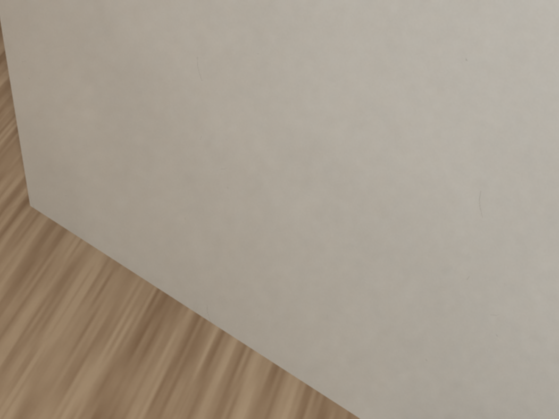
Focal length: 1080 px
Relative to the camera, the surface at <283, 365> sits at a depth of 39.2 centimeters.
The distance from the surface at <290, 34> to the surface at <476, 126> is 6.4 centimeters.
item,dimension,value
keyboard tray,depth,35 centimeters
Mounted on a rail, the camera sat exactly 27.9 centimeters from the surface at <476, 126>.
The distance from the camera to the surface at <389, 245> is 32.3 centimeters.
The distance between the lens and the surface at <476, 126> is 27.9 centimeters.
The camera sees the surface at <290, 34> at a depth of 31 centimeters.
